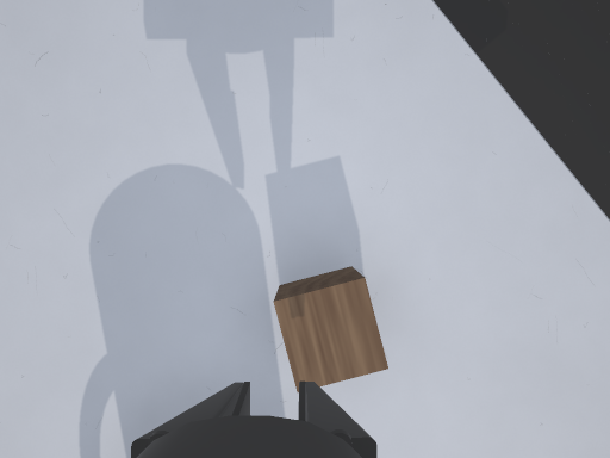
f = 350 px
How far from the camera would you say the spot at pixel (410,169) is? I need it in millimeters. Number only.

180

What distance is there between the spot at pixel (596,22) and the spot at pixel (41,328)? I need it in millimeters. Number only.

1245

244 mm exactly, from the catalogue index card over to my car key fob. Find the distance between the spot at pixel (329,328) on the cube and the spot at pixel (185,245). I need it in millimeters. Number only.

86

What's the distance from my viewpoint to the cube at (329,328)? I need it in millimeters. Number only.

142

